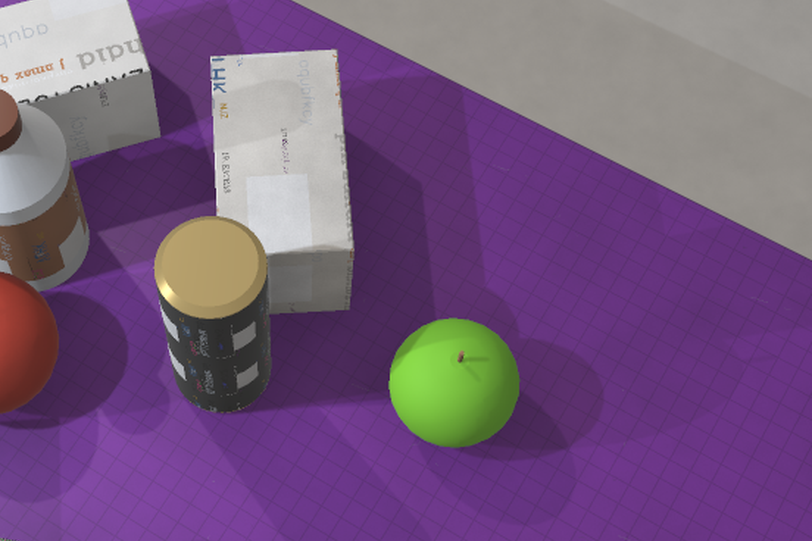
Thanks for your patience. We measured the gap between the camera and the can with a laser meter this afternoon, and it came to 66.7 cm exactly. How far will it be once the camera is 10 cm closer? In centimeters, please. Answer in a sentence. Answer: It works out to 56.7 cm.
